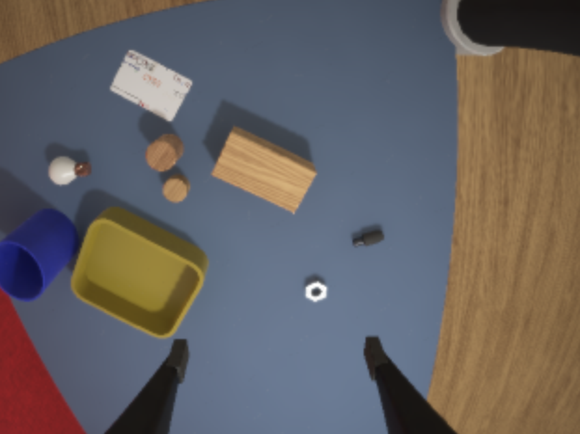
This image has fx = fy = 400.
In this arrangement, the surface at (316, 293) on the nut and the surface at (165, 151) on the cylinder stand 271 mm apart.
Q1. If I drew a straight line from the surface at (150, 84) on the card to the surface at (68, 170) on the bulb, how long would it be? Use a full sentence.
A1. The segment joining the surface at (150, 84) on the card and the surface at (68, 170) on the bulb has a length of 142 mm.

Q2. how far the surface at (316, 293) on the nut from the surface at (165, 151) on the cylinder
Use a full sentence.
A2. Taking depth into account, the surface at (316, 293) on the nut and the surface at (165, 151) on the cylinder are 271 mm apart.

